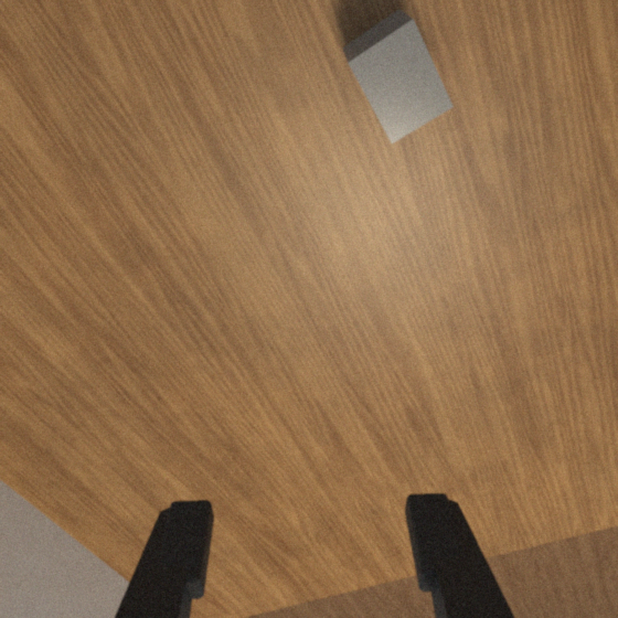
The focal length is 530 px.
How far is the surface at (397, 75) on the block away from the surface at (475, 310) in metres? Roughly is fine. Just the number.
0.22

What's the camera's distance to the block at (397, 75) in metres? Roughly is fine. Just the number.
0.29

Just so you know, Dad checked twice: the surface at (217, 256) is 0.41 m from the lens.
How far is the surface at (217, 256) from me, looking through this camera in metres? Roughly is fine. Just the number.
0.41

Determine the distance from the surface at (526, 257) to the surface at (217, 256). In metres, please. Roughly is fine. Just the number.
0.24

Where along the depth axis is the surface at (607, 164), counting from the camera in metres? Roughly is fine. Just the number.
0.37

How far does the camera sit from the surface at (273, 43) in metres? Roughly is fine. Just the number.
0.33

